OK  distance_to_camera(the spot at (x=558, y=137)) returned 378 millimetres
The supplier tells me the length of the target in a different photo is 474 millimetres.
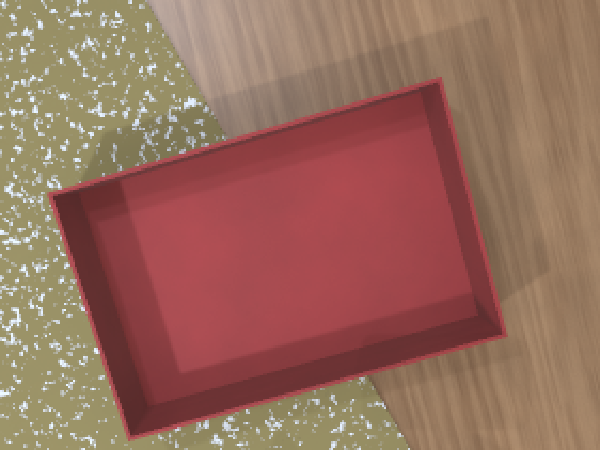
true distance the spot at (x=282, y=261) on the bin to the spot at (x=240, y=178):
45 millimetres
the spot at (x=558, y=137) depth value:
378 millimetres
